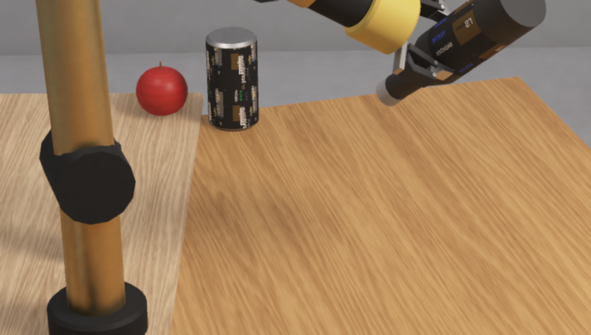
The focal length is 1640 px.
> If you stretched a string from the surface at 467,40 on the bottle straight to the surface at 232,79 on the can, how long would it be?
Somewhere around 0.52 meters.
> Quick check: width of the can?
Something like 0.07 meters.
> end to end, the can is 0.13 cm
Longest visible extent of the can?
Roughly 0.13 meters. The 0.13 cm figure must have the wrong number or unit.
